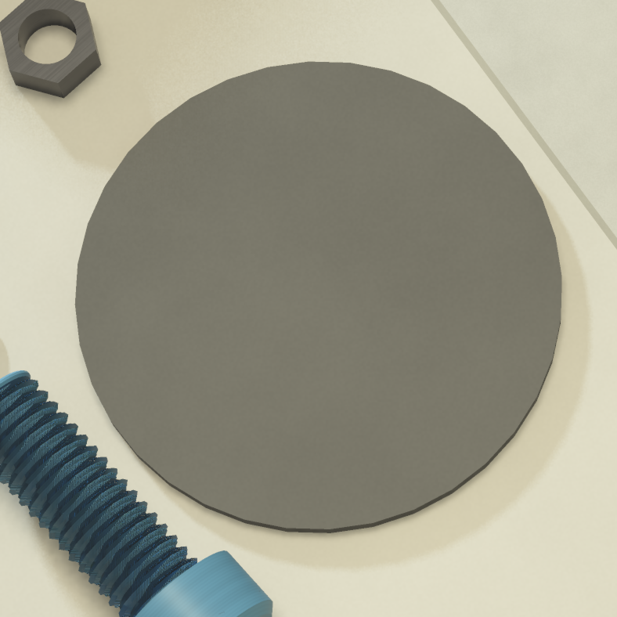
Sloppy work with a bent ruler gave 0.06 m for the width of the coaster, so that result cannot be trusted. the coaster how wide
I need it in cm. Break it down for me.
Distance ≈ 70.8 cm
Opposite edges: (76, 291), (560, 303)
Span in pixels = √((560 - 76)² + (303 - 291)²) = 484 px
Focal length ≈ 3300 px
True span = distance · span in pixels / focal length = 70.8 · 484 / 3300 = 10.4 cm
